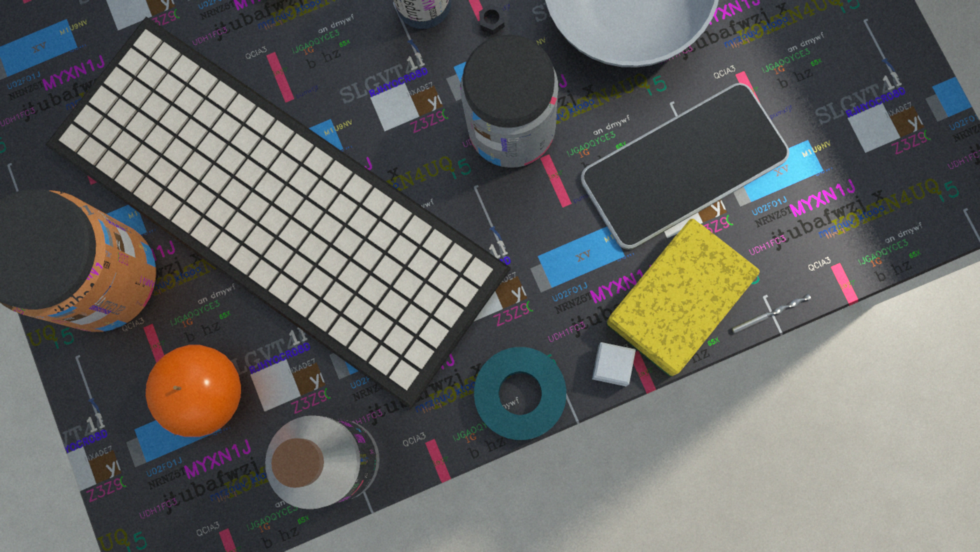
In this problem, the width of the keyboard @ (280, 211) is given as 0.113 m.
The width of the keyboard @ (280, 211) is 0.113 m.
